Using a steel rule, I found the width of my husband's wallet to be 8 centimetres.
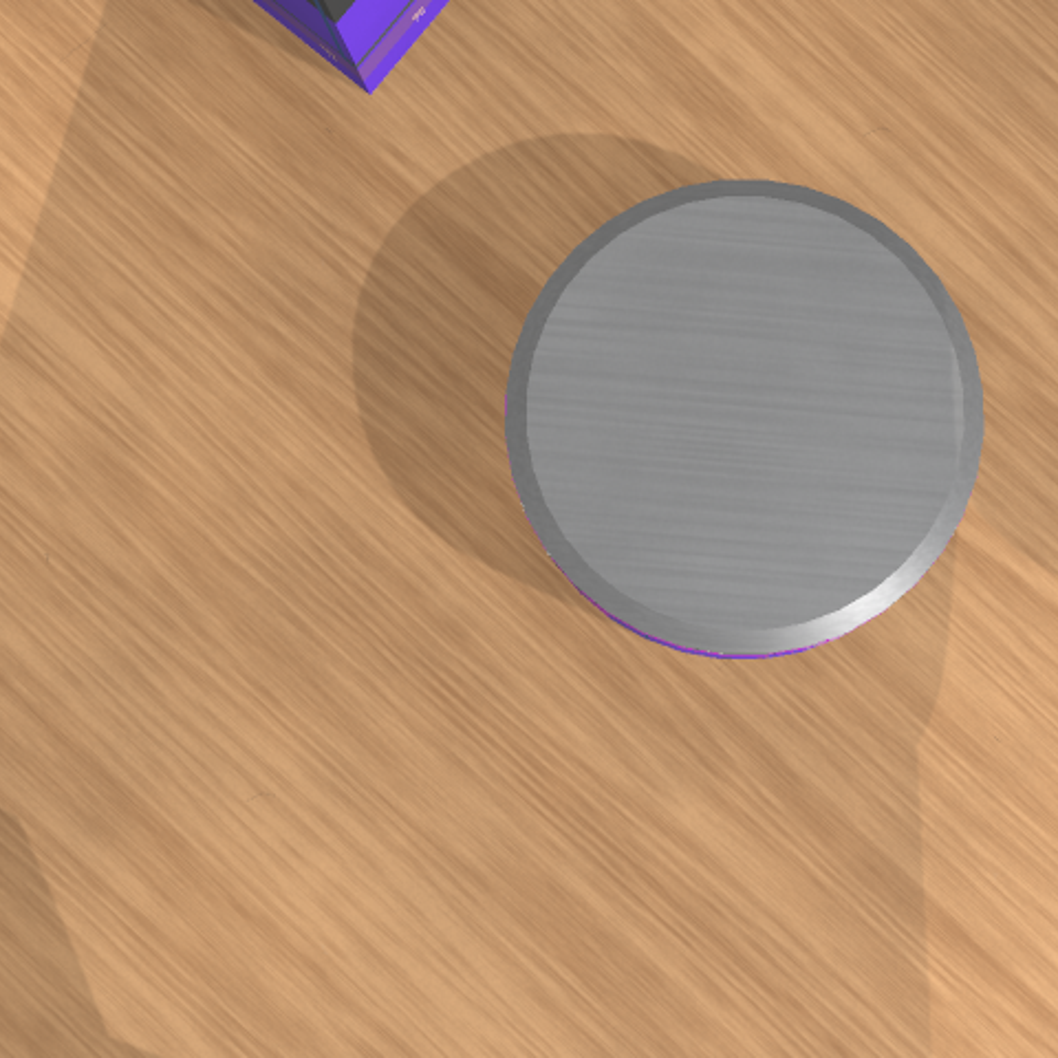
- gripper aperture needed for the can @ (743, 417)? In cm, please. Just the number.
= 8
